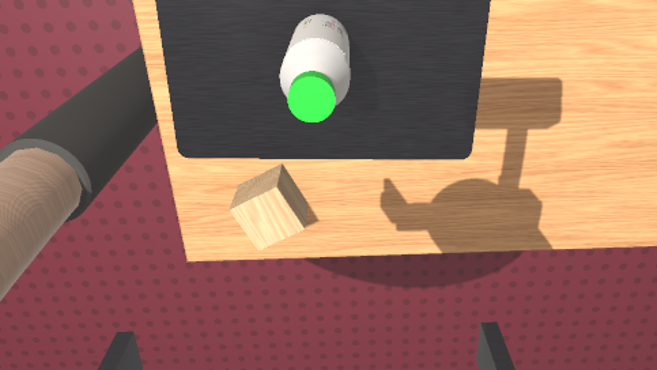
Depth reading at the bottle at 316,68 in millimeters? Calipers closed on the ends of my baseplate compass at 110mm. 362 mm
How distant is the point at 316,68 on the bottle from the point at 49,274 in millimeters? 1285 mm
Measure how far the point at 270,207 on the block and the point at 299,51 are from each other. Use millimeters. 172 mm
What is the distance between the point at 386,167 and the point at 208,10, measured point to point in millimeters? 215 mm
